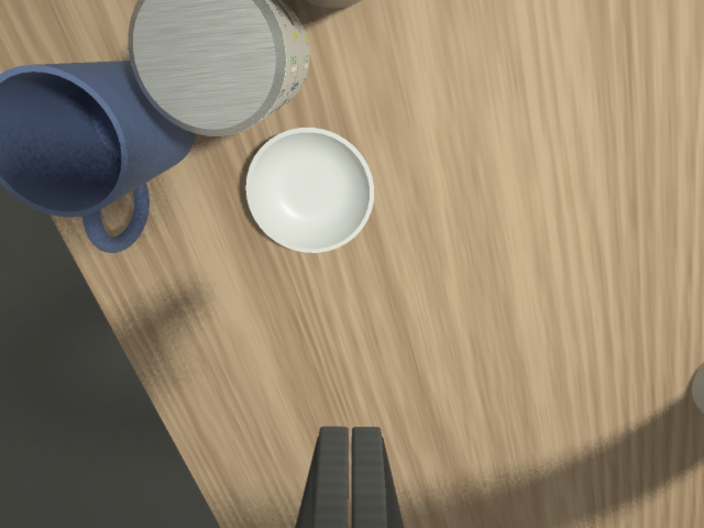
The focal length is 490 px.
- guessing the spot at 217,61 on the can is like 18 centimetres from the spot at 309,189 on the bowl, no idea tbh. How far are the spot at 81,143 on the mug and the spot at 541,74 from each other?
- 30.9 centimetres
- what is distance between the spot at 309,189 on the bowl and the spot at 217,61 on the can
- 14.1 centimetres
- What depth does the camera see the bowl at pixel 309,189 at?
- 35.9 centimetres
